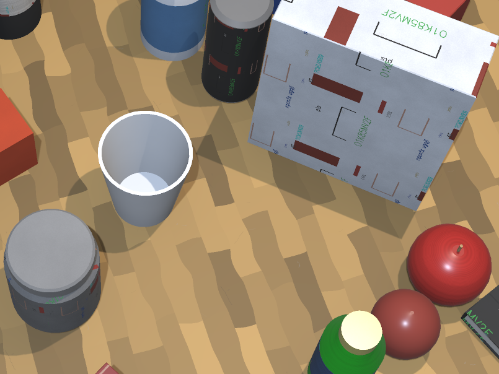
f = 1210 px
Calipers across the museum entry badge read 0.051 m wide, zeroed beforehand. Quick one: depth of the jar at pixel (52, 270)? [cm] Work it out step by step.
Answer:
Actual size ≈ 7.4 cm
Opposite edges: (4, 272), (100, 268)
Apparent size = √((100 - 4)² + (272 - 268)²) = 96 px
Distance = focal length × actual size / apparent size = 1210 × 7.4 / 96 = 93.3 cm
